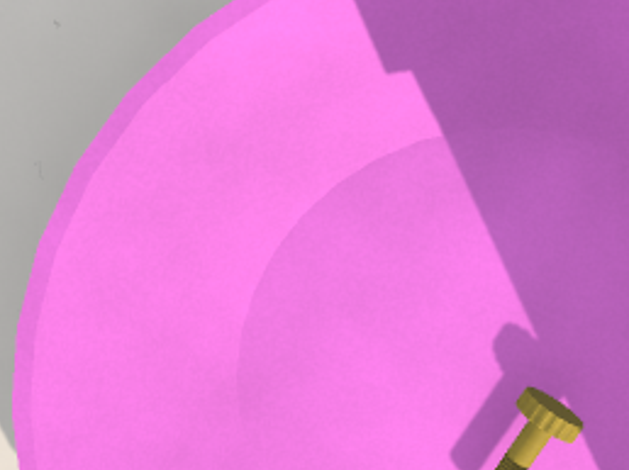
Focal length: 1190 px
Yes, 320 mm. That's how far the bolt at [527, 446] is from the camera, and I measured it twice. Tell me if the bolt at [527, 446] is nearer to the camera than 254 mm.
No.
